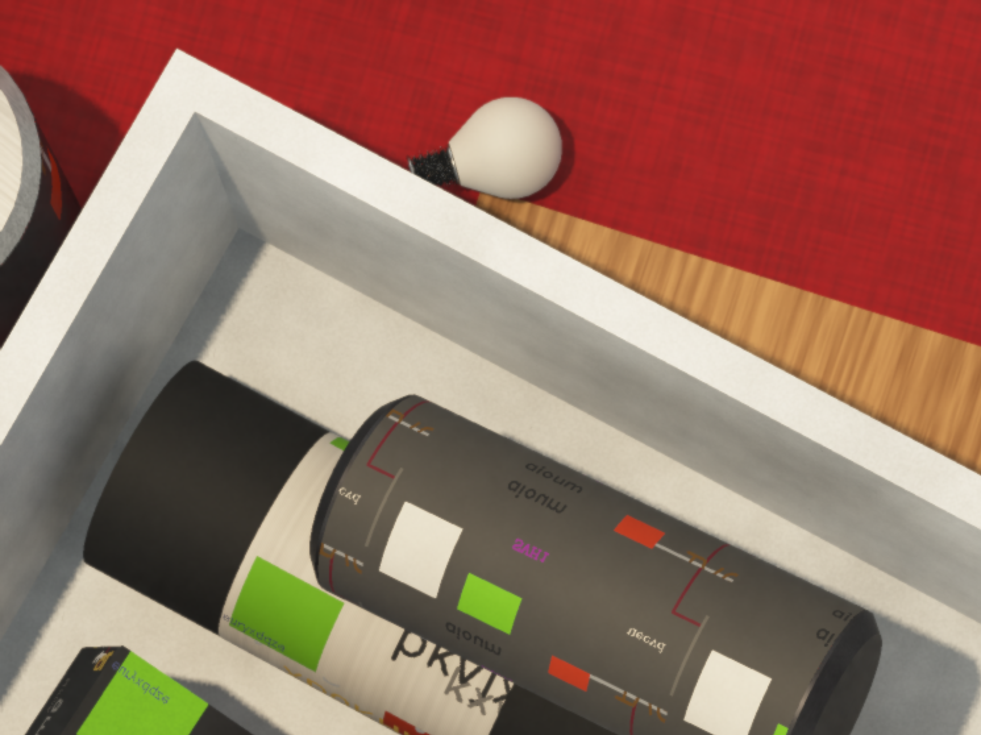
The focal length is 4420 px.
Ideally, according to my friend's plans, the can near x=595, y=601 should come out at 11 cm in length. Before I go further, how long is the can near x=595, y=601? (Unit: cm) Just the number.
14
